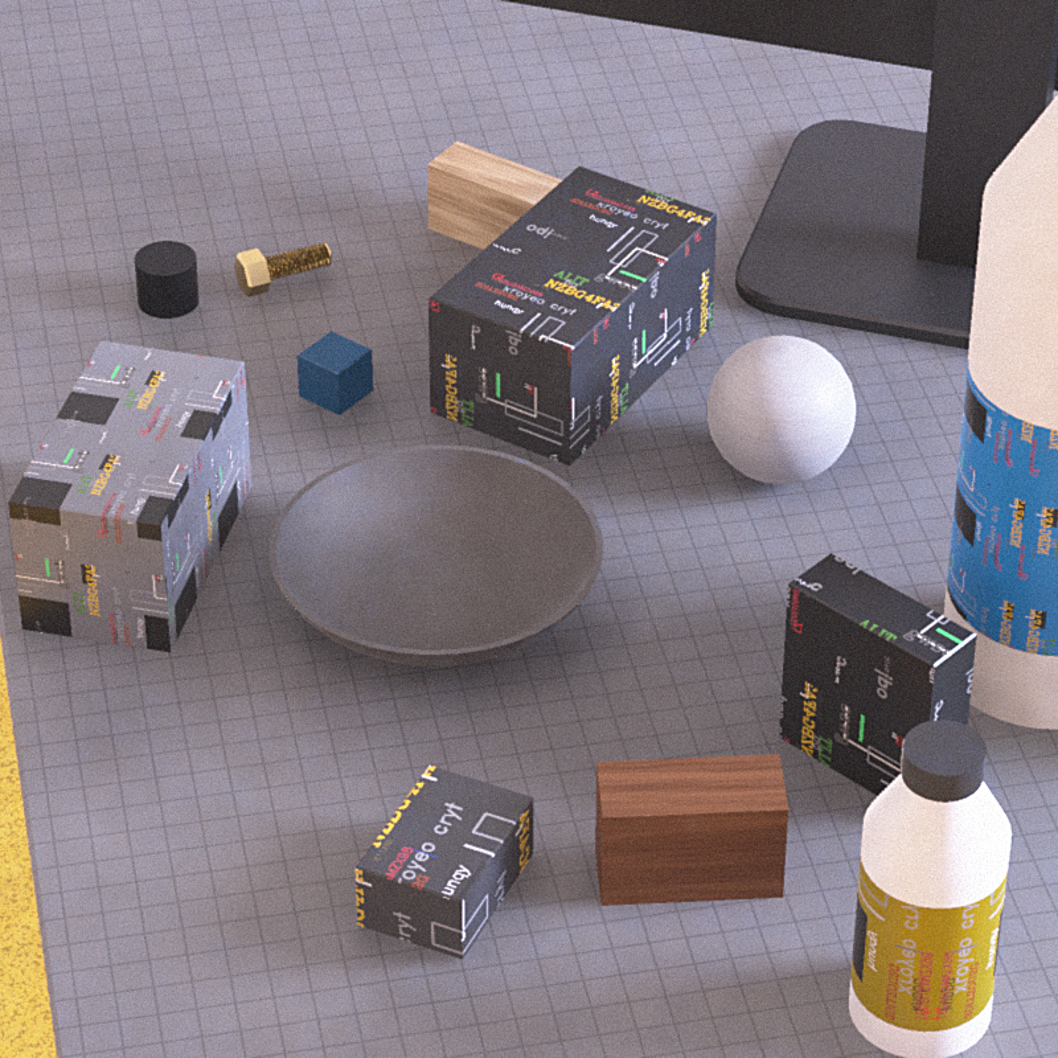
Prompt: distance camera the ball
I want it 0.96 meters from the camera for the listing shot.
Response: 1.61 meters

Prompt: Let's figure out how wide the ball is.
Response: 0.07 meters

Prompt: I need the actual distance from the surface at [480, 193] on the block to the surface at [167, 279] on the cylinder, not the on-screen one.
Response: 0.16 meters

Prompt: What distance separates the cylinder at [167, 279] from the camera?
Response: 1.73 meters

